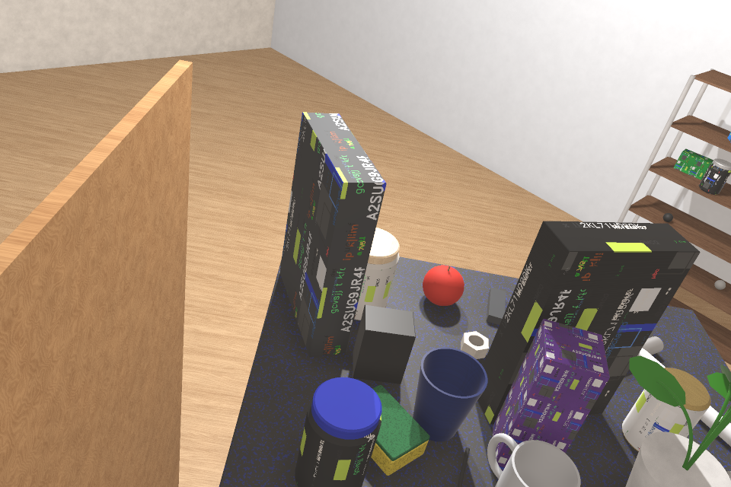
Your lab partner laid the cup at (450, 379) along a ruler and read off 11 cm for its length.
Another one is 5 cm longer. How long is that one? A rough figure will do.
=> 16 cm.
